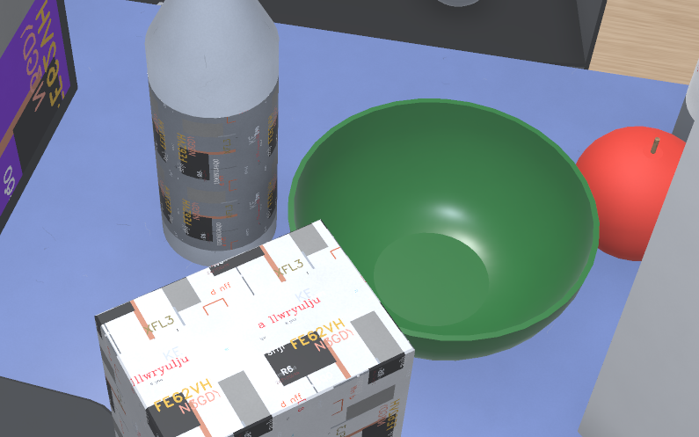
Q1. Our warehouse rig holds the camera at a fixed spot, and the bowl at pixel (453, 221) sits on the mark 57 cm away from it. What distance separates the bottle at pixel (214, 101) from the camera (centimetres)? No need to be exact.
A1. That's 47 cm.

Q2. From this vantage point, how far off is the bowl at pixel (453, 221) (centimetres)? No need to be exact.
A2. The camera is 57 cm from the bowl at pixel (453, 221).

